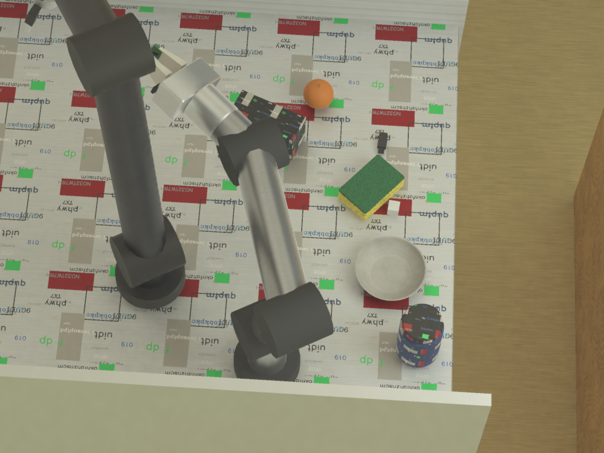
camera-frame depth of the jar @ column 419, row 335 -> Approximately 3.32 metres.
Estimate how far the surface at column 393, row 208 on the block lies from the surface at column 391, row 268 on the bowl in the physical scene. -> Approximately 0.12 metres.
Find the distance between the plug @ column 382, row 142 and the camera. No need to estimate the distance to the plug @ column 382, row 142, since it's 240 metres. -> 240 metres can't be right. It looks like about 3.63 metres.
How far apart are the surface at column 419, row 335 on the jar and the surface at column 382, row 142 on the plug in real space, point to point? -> Approximately 0.48 metres.
